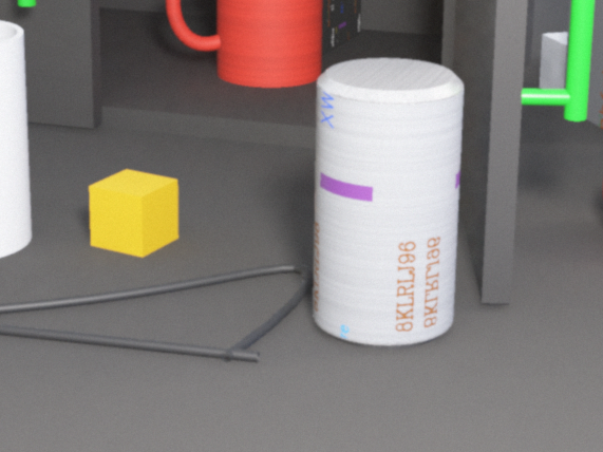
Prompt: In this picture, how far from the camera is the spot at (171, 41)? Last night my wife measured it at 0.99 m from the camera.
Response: Along the camera's viewing axis, the spot at (171, 41) is 0.99 m out.

